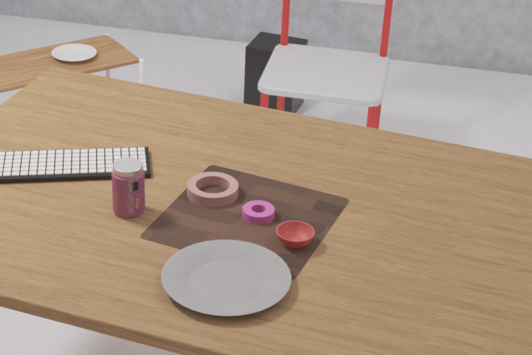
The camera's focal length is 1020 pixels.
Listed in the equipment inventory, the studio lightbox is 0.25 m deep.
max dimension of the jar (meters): 0.13
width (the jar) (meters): 0.07
